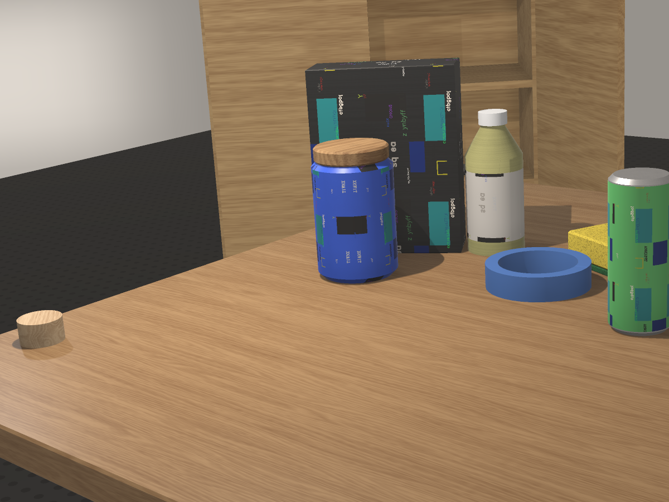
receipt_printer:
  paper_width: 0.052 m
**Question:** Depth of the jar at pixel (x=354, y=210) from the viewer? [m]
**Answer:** 1.131 m

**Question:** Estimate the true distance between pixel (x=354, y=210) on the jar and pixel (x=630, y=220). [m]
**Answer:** 0.293 m

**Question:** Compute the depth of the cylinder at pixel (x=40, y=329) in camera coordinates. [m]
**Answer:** 1.031 m

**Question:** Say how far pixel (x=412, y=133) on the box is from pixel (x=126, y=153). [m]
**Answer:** 5.388 m

